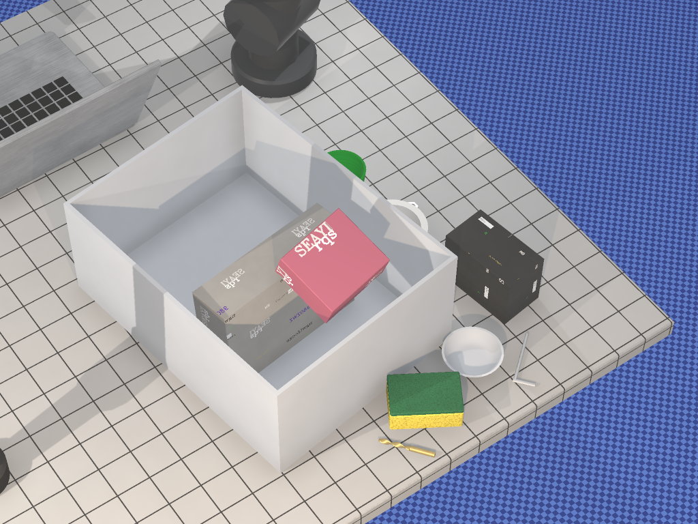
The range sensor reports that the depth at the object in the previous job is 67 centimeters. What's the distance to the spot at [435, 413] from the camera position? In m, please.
2.19
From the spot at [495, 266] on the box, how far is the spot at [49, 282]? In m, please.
0.59
